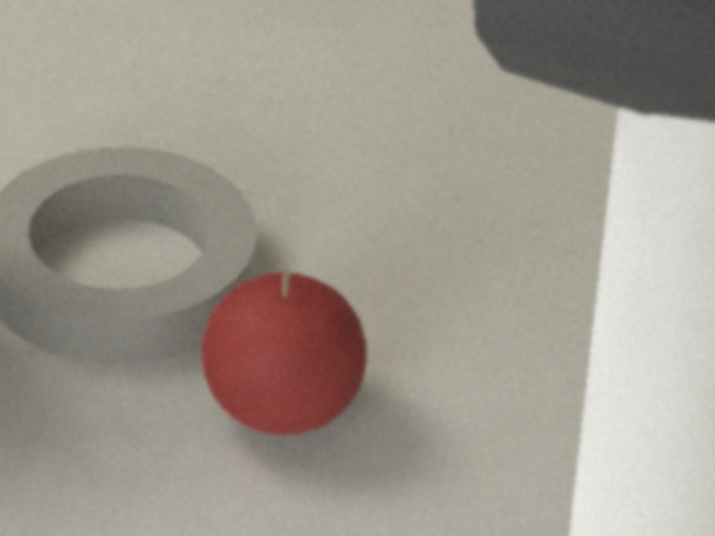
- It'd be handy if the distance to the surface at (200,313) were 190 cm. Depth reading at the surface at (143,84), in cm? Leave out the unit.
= 160
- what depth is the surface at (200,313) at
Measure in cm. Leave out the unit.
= 145
